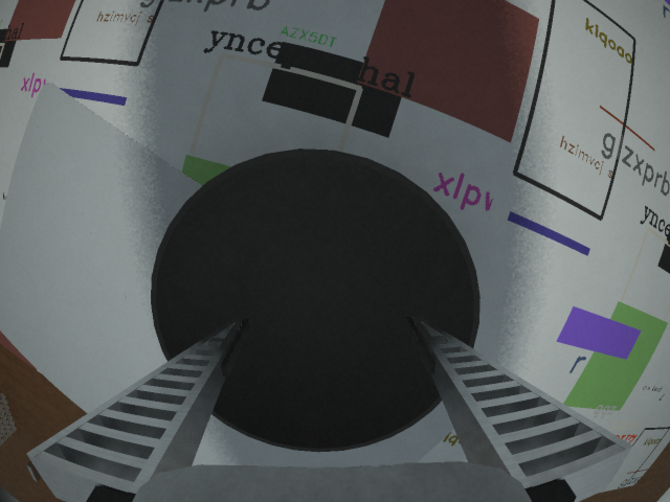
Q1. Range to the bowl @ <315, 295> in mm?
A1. about 184 millimeters

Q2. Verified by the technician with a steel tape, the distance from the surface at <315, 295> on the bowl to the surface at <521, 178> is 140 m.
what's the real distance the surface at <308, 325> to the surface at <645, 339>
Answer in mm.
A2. about 286 millimeters

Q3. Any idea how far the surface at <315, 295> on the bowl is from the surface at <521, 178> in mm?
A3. About 136 millimeters, going by the photo. Is 140 m a typo?

